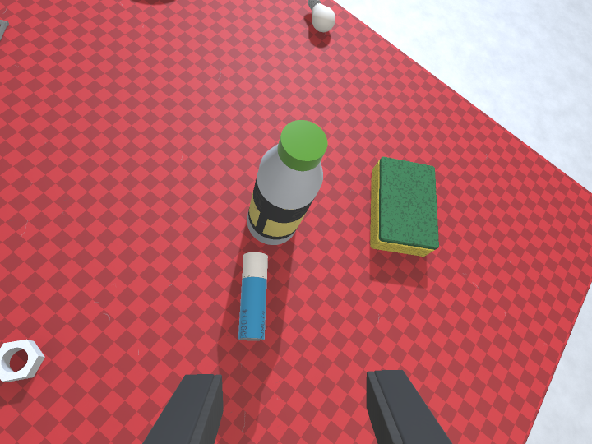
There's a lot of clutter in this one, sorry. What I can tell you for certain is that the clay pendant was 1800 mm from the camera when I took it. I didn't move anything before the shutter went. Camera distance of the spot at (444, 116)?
472 mm
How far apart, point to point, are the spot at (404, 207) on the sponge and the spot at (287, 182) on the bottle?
152 mm
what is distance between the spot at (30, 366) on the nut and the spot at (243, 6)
415 mm
